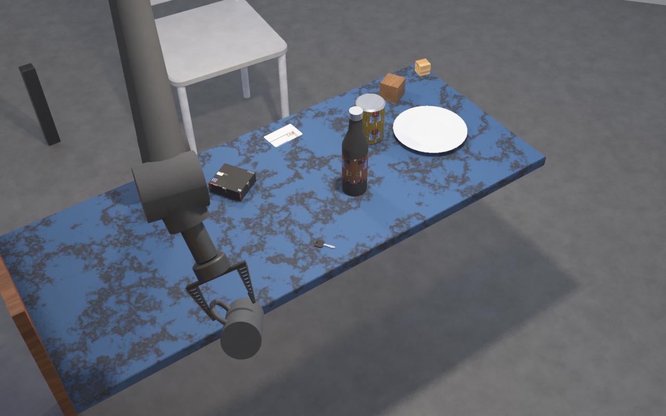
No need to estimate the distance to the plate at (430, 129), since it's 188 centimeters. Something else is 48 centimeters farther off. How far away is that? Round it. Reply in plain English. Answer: That comes to 236 centimeters.
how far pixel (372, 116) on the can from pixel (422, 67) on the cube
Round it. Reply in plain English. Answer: As the crow flies, pixel (372, 116) on the can to pixel (422, 67) on the cube is 34 centimeters.
